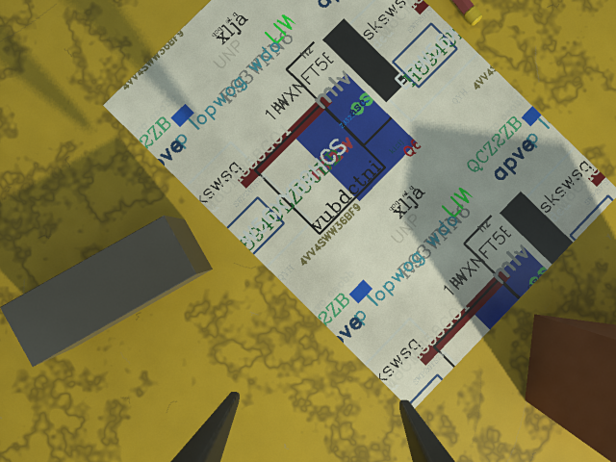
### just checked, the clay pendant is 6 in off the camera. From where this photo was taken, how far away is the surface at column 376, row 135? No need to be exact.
The camera is 10 in from the surface at column 376, row 135.

